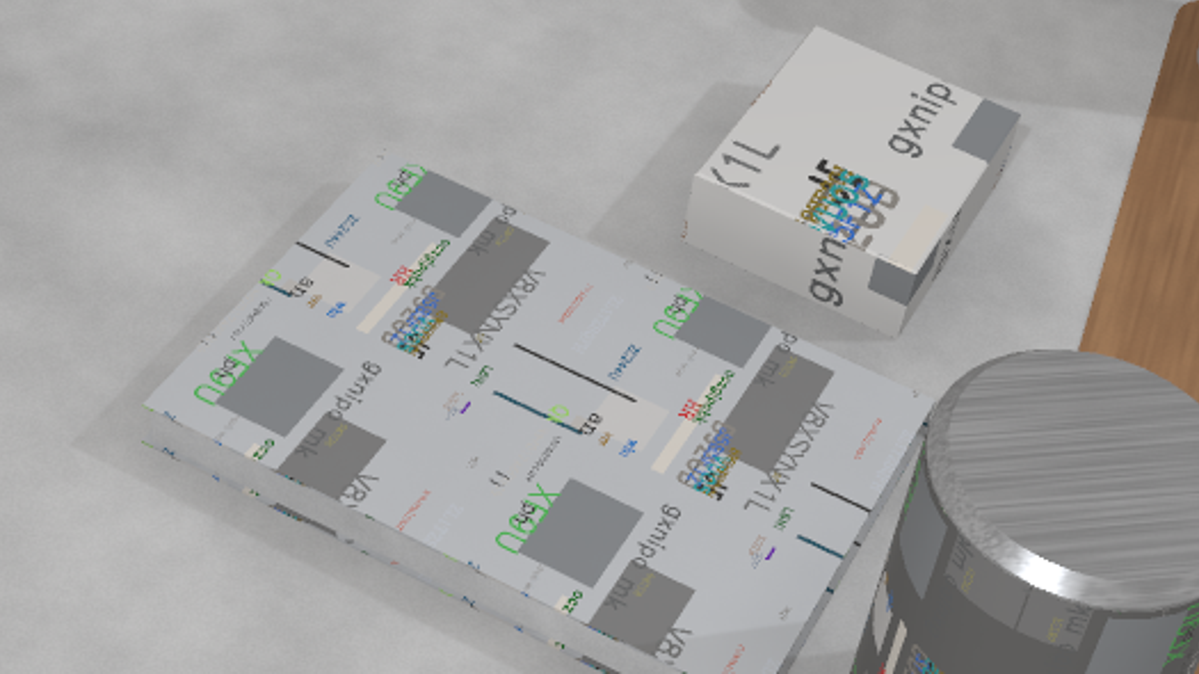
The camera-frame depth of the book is 658mm.
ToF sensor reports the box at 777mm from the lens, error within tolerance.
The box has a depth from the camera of 777mm.
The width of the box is 79mm.
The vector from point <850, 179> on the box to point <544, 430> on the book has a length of 137mm.
